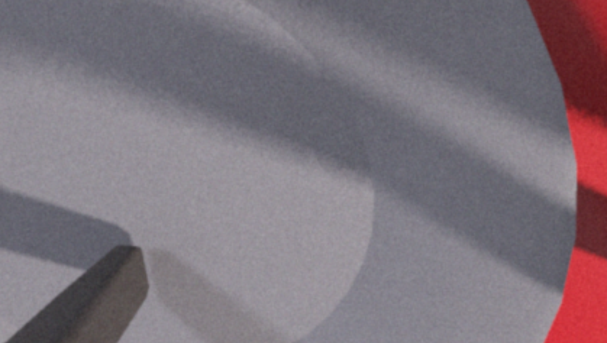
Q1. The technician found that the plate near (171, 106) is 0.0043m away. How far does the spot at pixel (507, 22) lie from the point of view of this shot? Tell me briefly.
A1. About 0.082m from the camera.

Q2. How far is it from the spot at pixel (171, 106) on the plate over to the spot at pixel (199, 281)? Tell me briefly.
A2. Close to 0.038m.

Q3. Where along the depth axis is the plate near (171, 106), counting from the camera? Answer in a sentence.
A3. Roughly 0.113m. The 0.0043m figure must have the wrong number or unit.

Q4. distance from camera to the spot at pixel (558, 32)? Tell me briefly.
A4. Around 0.097m.

